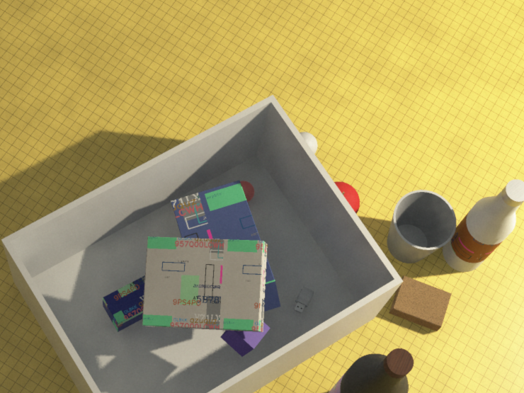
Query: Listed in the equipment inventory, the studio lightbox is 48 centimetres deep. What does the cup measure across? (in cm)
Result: 10
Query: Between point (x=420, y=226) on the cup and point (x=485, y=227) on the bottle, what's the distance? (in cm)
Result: 16
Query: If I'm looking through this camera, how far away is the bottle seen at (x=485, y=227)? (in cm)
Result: 143
